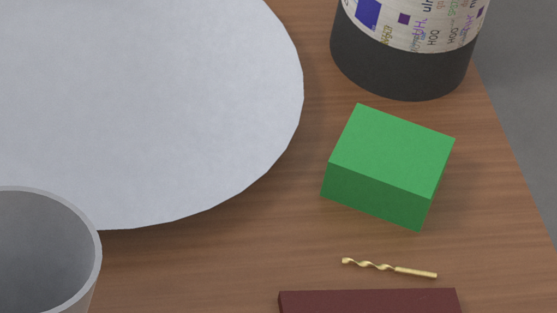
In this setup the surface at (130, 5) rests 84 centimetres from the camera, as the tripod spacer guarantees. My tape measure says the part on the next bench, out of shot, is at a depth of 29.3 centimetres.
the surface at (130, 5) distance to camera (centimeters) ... 84
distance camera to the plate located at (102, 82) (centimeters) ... 79.5
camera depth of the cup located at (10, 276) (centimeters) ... 64.9
